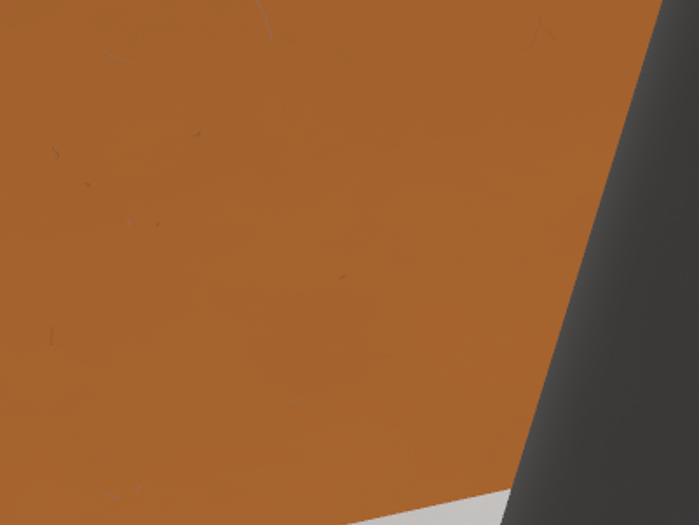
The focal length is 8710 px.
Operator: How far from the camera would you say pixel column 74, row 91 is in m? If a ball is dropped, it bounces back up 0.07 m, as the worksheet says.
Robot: About 2.58 m
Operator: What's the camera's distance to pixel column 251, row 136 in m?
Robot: About 2.56 m
